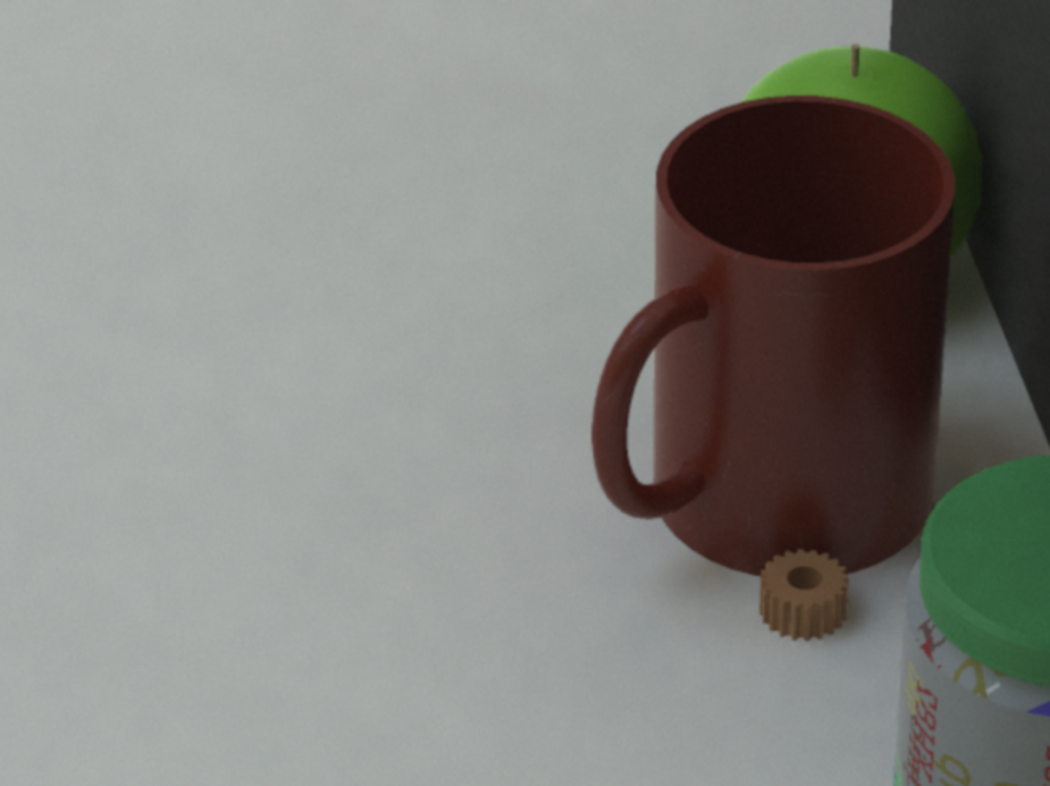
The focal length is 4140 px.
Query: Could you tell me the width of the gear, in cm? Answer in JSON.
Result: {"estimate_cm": 2.4}
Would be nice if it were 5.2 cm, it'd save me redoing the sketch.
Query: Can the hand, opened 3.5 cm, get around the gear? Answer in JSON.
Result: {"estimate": true}
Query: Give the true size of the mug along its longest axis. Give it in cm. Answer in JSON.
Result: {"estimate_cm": 13.6}
